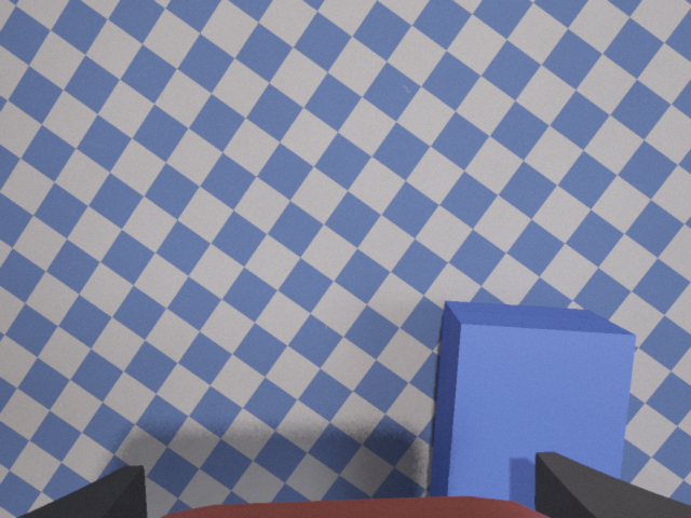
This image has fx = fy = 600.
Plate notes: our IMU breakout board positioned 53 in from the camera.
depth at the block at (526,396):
6.6 in
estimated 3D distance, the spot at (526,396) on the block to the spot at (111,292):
5.5 in
